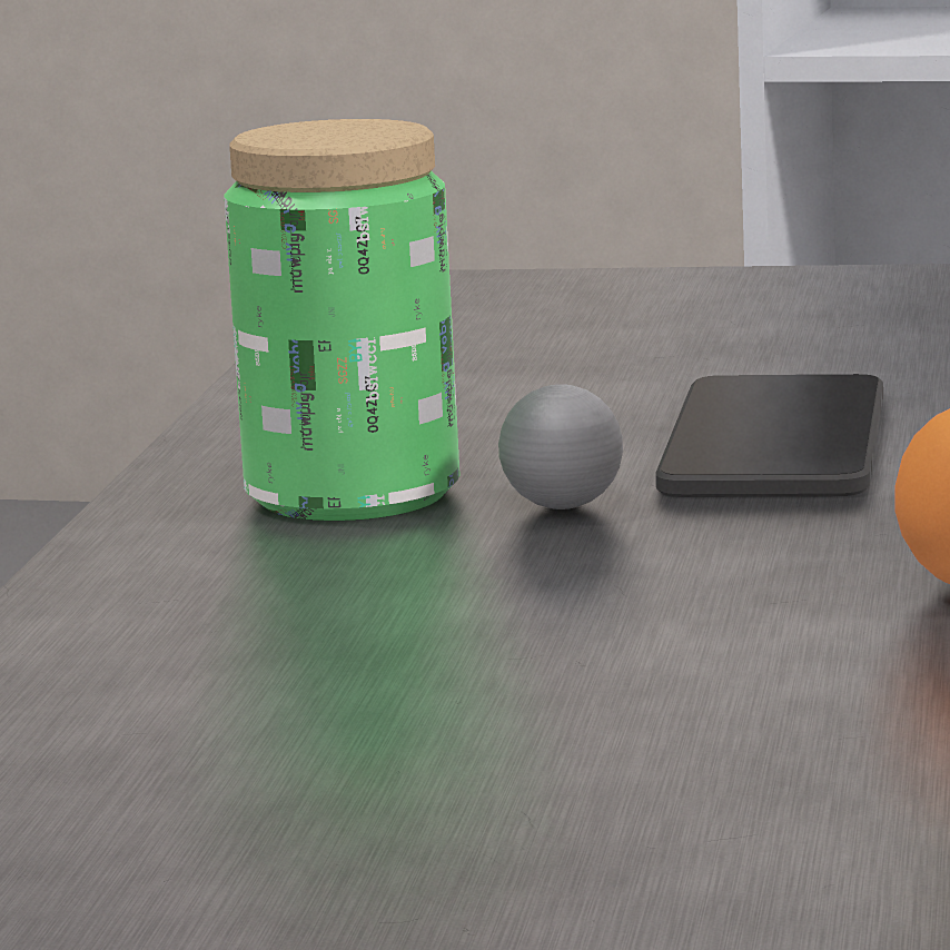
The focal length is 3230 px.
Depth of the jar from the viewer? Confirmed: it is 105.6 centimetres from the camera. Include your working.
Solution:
Depth ≈ 105.6 cm (given)
There's nothing to calculate: the depth is 105.6 cm.
